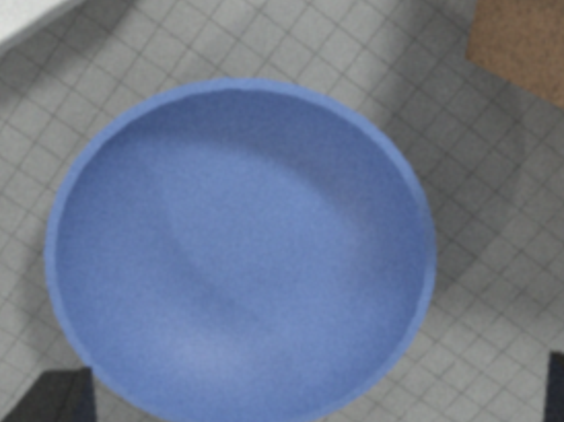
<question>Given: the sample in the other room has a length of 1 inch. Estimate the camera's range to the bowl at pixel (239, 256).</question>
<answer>8.7 inches</answer>
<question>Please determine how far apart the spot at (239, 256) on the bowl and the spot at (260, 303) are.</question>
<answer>0.7 inches</answer>
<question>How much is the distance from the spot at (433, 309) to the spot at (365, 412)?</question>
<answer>1.9 inches</answer>
